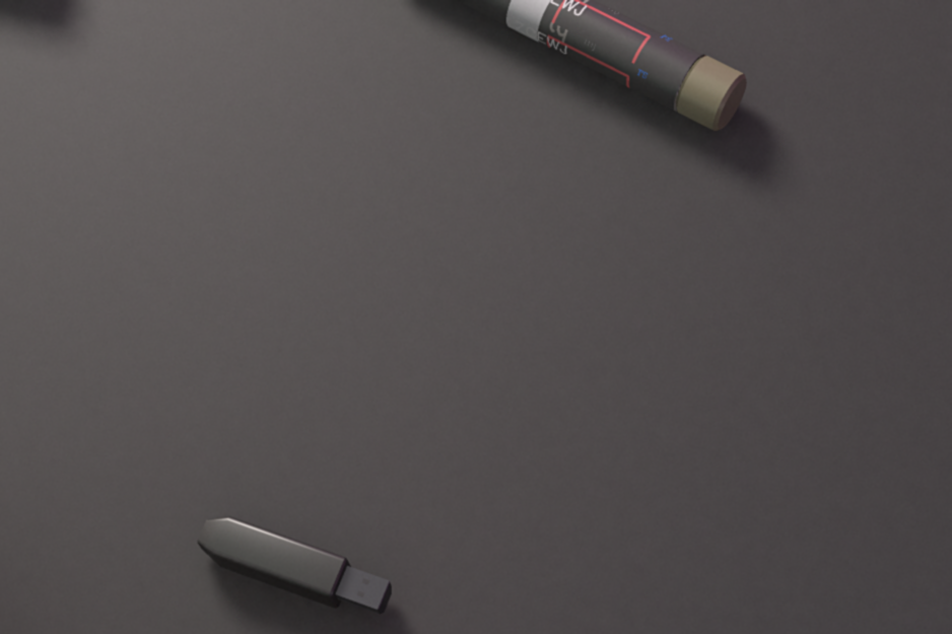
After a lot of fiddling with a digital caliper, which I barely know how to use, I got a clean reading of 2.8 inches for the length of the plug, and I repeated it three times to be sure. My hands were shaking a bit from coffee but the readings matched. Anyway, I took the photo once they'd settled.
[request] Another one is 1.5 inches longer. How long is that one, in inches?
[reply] 4.3 inches.
